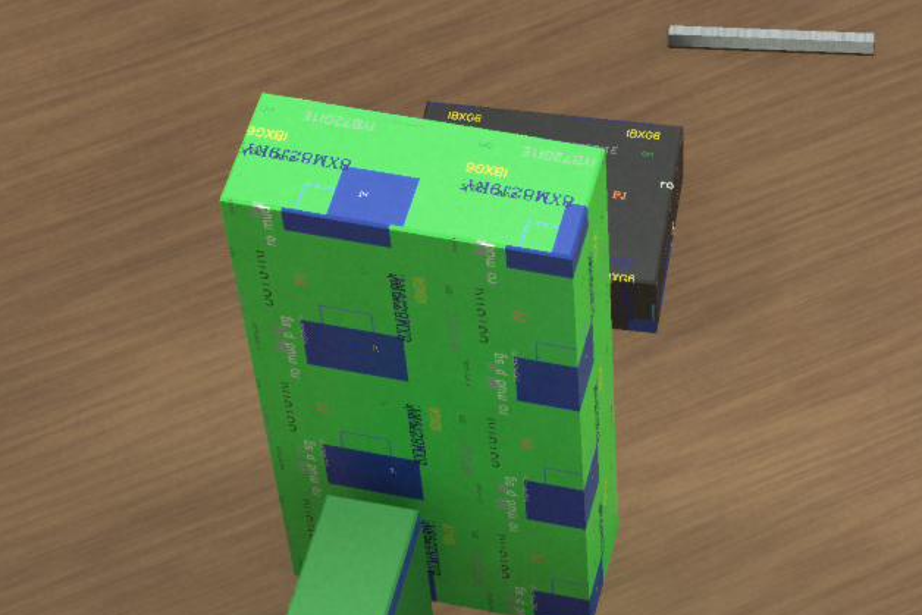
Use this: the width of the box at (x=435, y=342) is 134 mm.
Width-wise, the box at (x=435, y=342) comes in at 134 mm.
